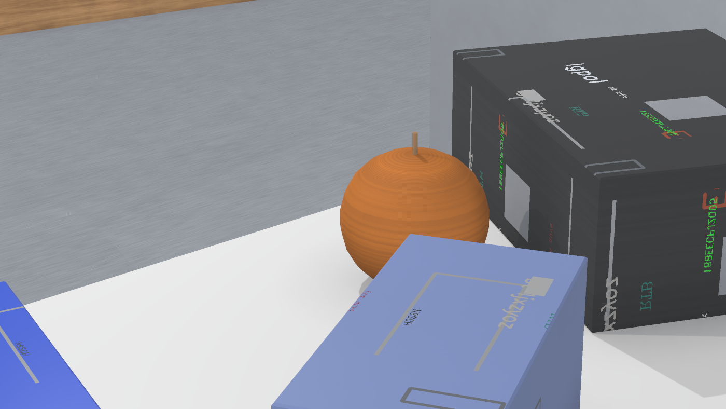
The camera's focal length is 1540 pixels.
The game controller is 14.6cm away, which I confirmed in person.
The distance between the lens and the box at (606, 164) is 65.8cm.
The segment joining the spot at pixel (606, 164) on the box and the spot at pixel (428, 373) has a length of 20.7cm.
